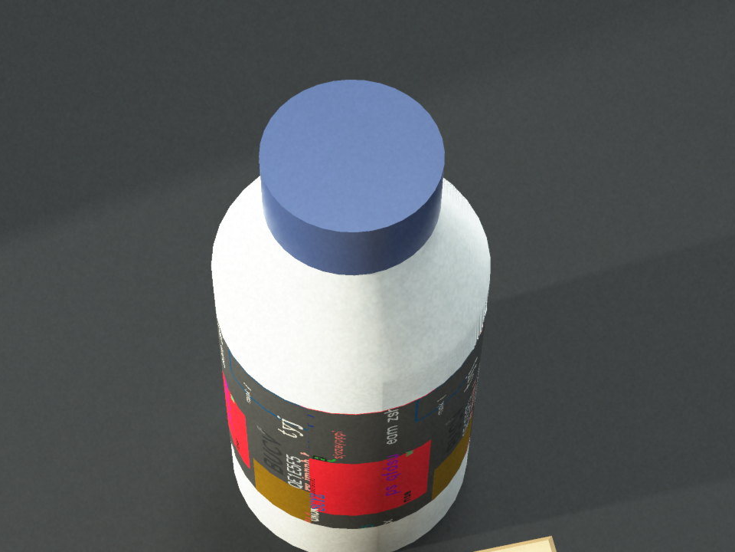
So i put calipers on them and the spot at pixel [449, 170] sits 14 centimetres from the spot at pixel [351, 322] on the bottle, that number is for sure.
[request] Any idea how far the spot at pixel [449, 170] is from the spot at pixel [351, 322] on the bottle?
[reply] Based on your figure, 14 centimetres.
